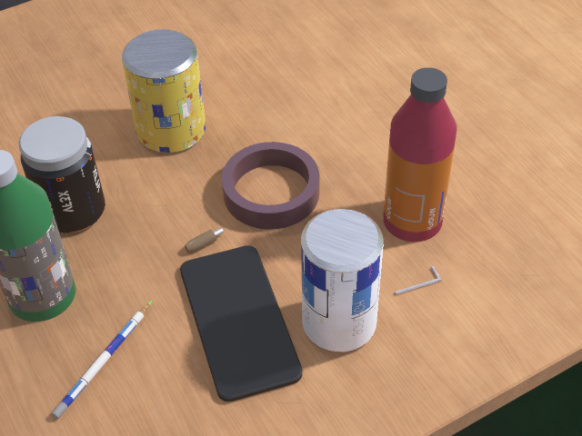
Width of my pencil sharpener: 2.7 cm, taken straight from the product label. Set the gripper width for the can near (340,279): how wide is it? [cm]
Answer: 6.3
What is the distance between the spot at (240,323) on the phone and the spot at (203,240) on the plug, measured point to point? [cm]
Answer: 10.2
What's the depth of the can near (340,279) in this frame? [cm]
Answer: 75.4
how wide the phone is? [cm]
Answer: 7.4
